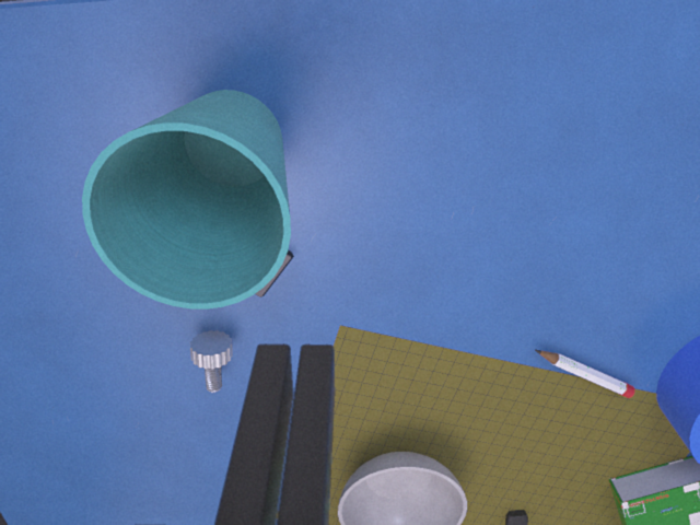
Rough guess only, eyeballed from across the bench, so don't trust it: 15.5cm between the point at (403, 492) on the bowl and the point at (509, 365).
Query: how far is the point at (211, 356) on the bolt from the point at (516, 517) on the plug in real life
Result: The straight-line distance between the point at (516, 517) on the plug and the point at (211, 356) on the bolt is 32cm.
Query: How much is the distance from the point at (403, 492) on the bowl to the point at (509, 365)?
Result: Taking depth into account, the point at (403, 492) on the bowl and the point at (509, 365) are 15.7cm apart.
